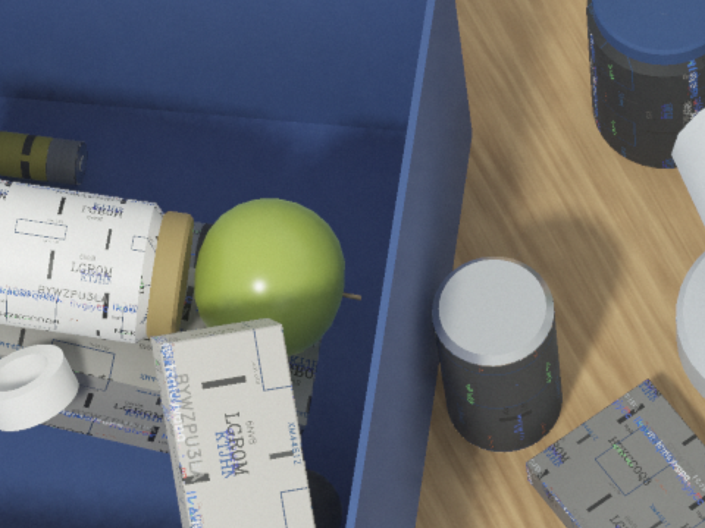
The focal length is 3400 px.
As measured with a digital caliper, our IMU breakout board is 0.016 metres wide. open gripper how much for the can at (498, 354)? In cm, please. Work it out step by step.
Depth ~ 184.1 cm
Endpoints: (439, 364), (557, 344)
Size in the image = sqrt((557 - 439)**2 + (364 - 344)**2) = 120 px
Real size = depth * size in the image / focal length = 184.1 * 120 / 3400 = 6.5 cm
